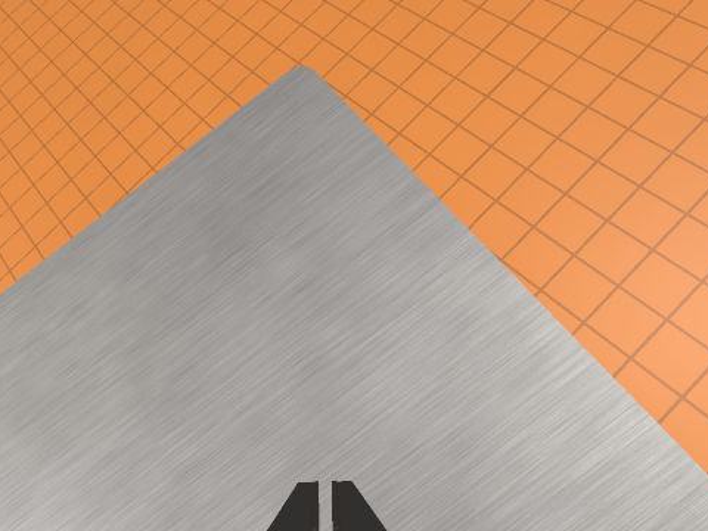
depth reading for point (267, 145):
22.8 cm
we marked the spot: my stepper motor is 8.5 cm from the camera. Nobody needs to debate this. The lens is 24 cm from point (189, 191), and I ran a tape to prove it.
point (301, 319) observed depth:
20.3 cm
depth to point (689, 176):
18.8 cm
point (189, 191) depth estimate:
24 cm
